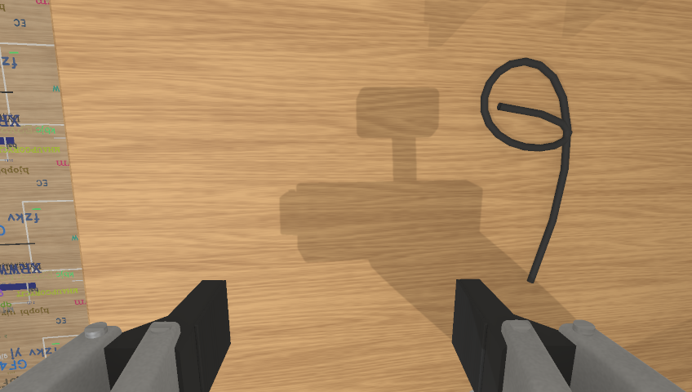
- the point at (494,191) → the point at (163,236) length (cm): 28.9
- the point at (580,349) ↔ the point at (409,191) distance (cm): 26.6
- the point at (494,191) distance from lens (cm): 36.9
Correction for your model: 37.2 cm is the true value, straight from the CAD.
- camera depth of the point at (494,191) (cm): 37.2
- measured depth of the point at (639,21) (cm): 36.5
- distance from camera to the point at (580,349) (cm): 9.1
